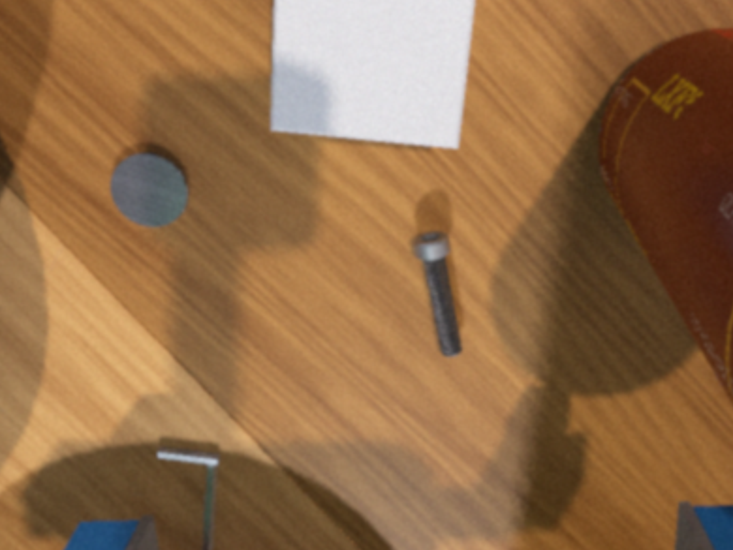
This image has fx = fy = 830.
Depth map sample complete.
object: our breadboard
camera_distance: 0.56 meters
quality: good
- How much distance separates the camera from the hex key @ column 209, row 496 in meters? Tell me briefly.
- 0.25 meters or so.
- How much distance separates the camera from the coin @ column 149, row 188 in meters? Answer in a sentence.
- I'd say 0.21 meters.
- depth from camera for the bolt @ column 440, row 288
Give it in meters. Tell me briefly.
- About 0.21 meters from the camera.
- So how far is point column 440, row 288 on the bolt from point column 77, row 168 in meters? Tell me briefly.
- About 0.1 meters, straight-line.
